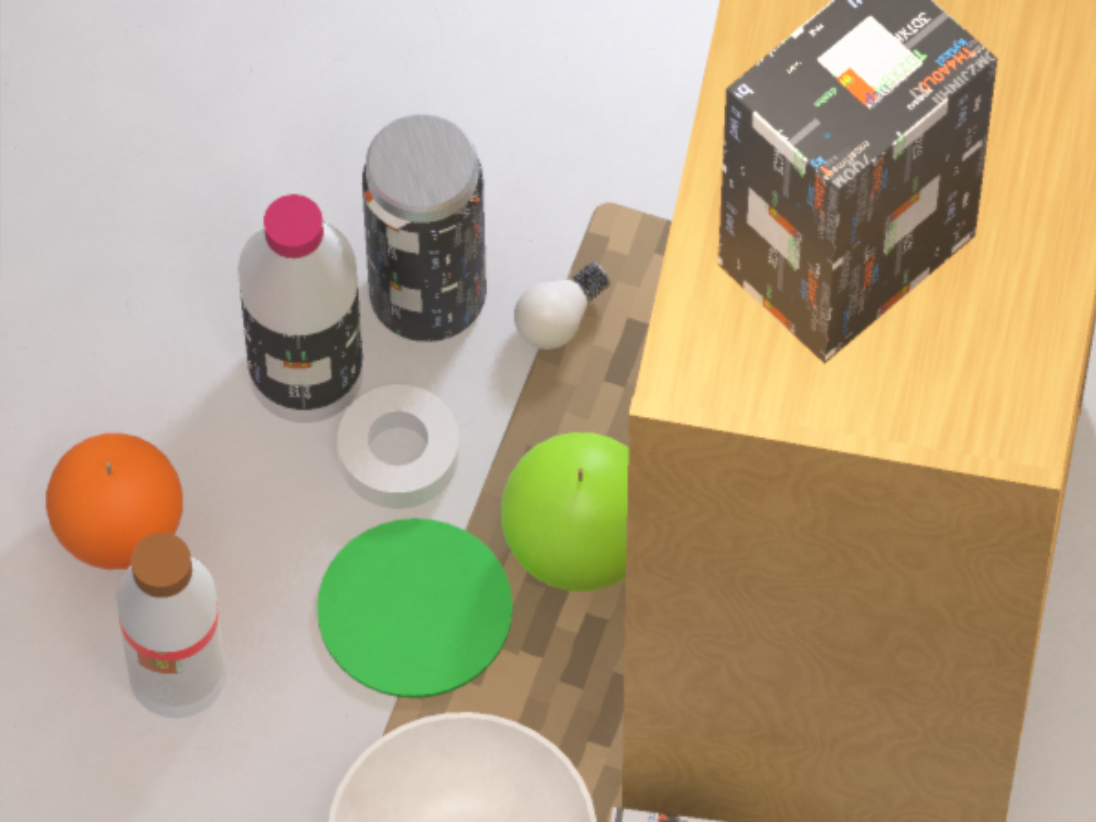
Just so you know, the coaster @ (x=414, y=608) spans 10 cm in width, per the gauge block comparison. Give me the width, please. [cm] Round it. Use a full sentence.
The span of the coaster @ (x=414, y=608) from edge to edge is 10 cm.
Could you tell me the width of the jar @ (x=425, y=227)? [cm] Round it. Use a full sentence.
Edge to edge, the jar @ (x=425, y=227) spans 6 cm.
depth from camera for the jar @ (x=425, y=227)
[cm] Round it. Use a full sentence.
The camera sees the jar @ (x=425, y=227) at a depth of 306 cm.
